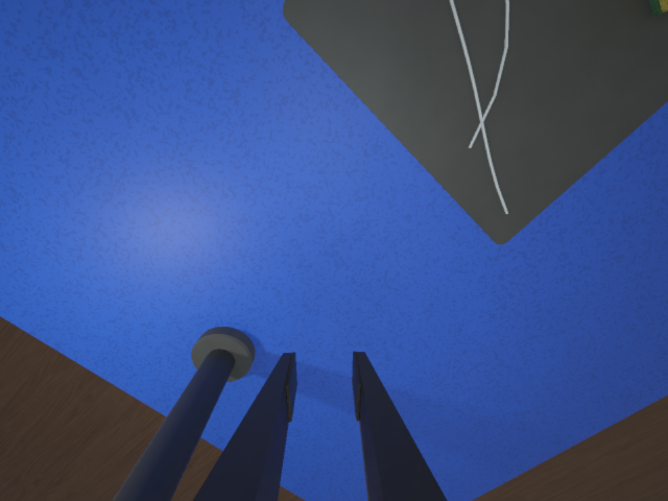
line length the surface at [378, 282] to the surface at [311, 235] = 11.8 cm
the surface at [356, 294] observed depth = 35.3 cm
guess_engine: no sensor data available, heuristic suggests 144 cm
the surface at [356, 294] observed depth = 35.3 cm
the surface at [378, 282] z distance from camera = 34.7 cm
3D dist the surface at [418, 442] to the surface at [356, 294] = 33.7 cm
